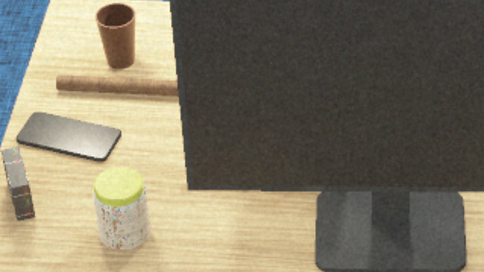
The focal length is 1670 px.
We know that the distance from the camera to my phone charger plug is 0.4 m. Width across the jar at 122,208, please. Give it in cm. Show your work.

Depth ≈ 240.9 cm
Endpoints: (96, 211), (147, 204)
Size in the image = √((147 − 96)² + (211 − 204)²) = 51 px
True size = depth × size in the image ÷ focal length = 240.9 × 51 ÷ 1670 = 7.4 cm
